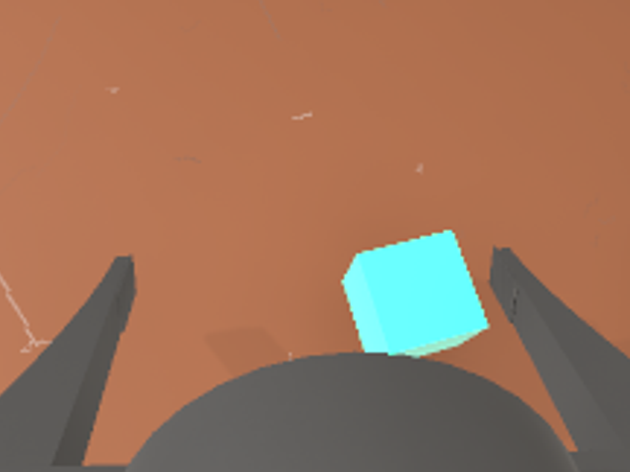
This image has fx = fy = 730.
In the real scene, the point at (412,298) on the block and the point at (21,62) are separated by 13 centimetres, point to point.
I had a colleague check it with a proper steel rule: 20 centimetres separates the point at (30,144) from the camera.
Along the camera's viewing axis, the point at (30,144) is 20 centimetres out.
